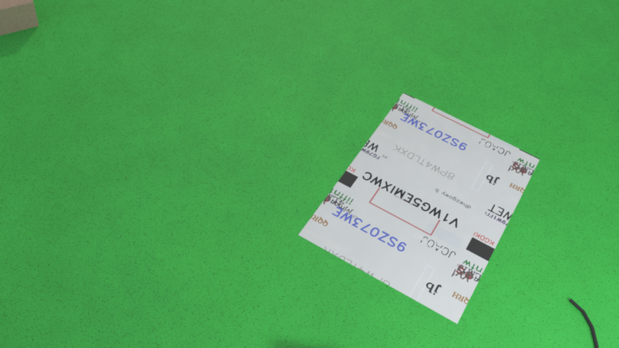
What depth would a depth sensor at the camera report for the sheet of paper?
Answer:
920 mm
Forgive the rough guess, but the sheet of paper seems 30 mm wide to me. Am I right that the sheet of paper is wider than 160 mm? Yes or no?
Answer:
Yes
